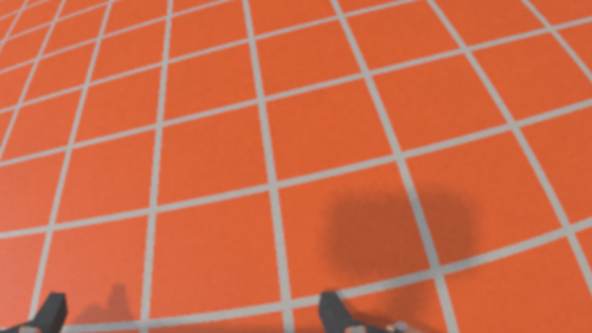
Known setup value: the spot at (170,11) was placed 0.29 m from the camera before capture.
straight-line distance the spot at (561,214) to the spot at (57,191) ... 0.214 m
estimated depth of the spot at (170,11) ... 0.29 m
